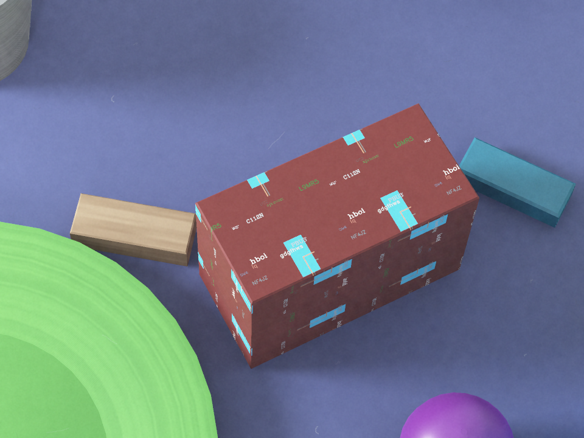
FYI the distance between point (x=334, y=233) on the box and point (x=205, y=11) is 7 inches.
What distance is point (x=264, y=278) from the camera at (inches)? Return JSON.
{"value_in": 25.3}
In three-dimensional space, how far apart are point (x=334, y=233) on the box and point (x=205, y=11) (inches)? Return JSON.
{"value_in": 7}
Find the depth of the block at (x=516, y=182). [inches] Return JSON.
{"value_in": 28.8}
